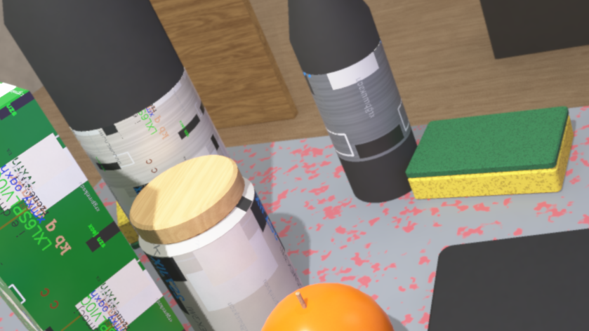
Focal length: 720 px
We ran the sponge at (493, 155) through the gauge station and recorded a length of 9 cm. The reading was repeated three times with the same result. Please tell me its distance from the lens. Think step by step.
Actual size = 9.0 cm, as given
Edges: (408, 165), (570, 147)
Size in pixels = √((570 − 408)² + (165 − 147)²) = 163 px
Distance = focal length × actual size / size in pixels = 720 × 9.0 / 163 = 39.8 cm
